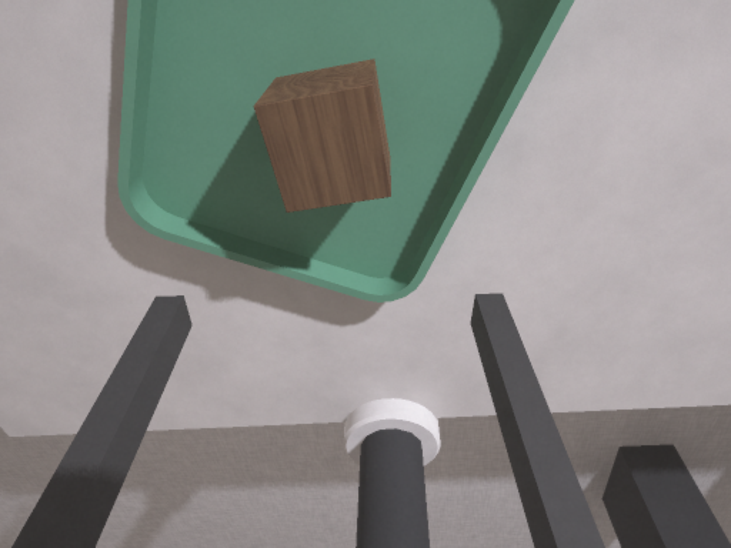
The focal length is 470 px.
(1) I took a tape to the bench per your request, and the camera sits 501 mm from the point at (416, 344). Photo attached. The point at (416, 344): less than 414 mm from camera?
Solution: No.
